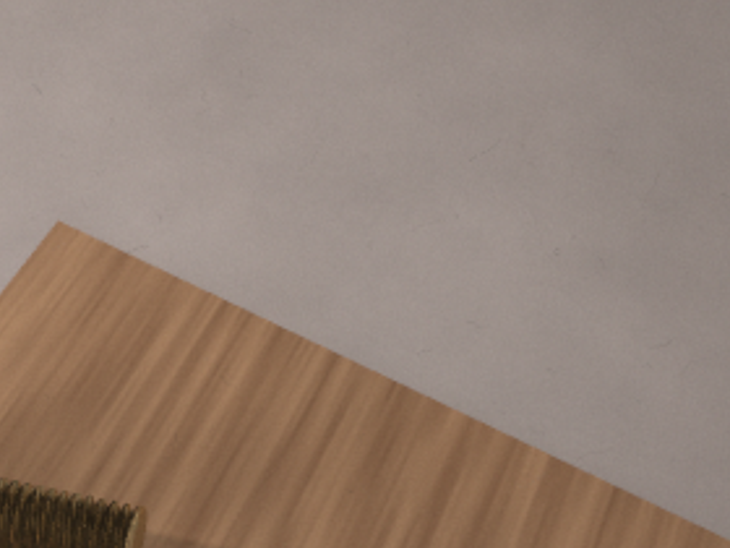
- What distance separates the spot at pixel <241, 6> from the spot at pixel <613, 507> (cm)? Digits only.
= 21.8
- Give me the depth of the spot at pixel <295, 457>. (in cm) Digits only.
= 24.5
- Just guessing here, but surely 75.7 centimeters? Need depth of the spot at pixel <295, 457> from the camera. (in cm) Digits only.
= 24.5
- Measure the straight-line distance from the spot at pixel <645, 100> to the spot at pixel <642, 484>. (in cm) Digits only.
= 14.5
